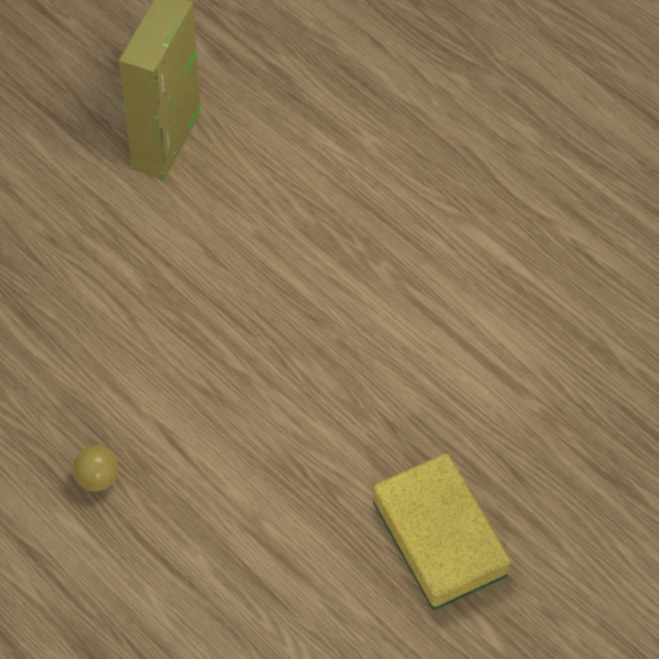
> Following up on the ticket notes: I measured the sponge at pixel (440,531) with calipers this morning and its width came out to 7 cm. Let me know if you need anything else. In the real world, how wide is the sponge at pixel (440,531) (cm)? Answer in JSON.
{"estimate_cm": 7}
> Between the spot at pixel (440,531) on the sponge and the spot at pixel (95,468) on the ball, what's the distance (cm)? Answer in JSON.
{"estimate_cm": 27}
